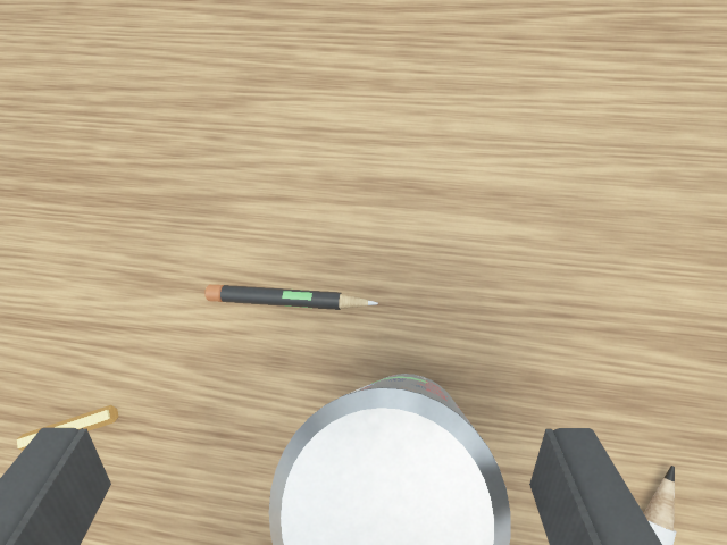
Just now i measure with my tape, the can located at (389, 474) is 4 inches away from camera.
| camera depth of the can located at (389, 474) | 4 inches |
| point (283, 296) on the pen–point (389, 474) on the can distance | 6 inches |
